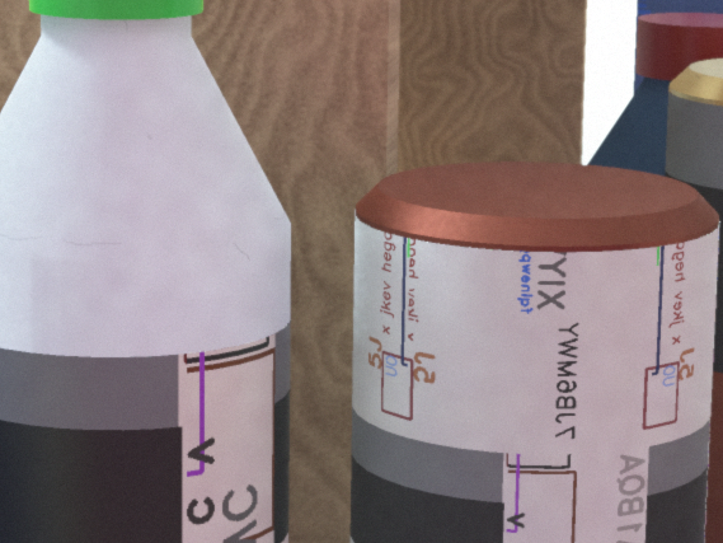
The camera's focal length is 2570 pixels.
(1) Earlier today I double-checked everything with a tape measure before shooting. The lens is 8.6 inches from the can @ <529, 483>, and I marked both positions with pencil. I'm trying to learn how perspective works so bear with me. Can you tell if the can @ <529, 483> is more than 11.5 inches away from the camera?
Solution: No
